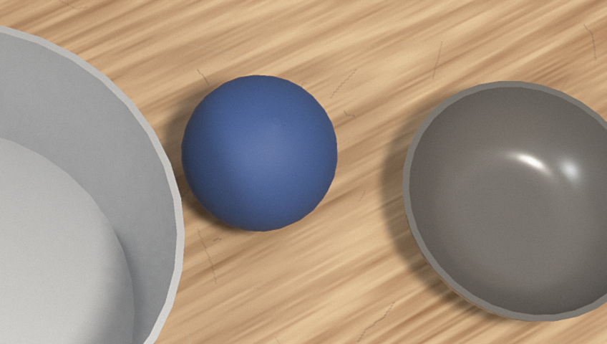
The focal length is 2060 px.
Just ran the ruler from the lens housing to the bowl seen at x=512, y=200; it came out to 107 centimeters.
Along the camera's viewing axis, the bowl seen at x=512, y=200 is 107 centimeters out.
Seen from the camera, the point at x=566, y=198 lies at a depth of 108 centimeters.
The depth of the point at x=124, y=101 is 93 centimeters.
